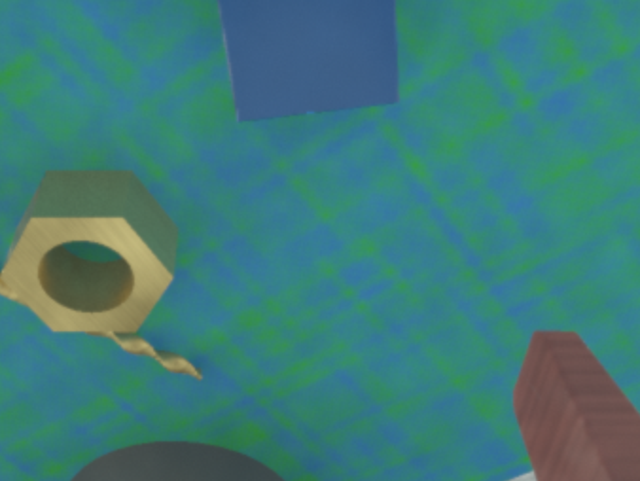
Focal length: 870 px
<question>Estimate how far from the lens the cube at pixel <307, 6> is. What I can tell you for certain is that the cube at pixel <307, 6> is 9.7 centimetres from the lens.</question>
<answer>9.7 centimetres</answer>
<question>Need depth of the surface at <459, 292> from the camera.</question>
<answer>15.3 centimetres</answer>
